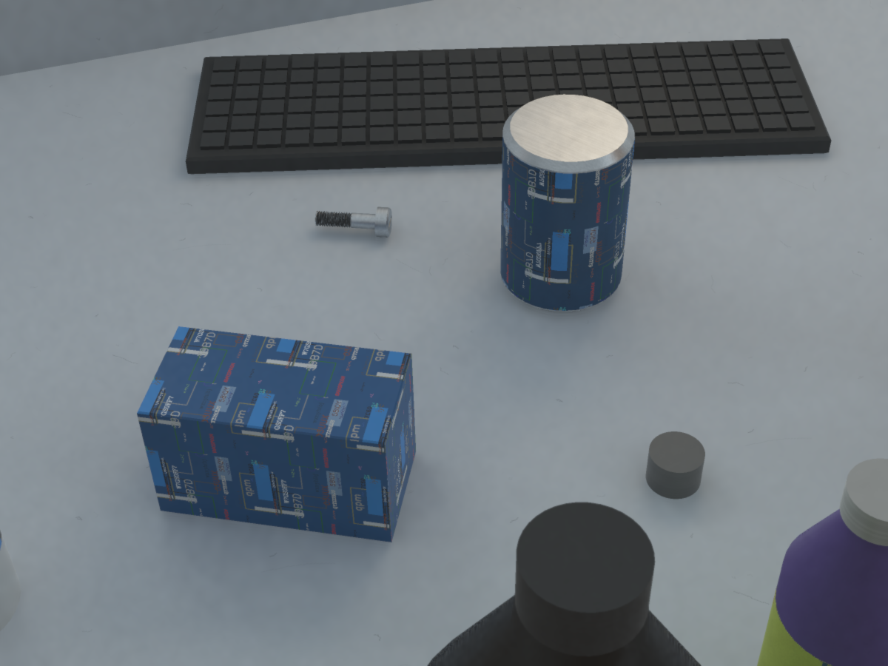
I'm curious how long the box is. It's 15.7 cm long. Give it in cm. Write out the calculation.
True size ≈ 15.7 cm (from the question)
So the length is 15.7 cm.
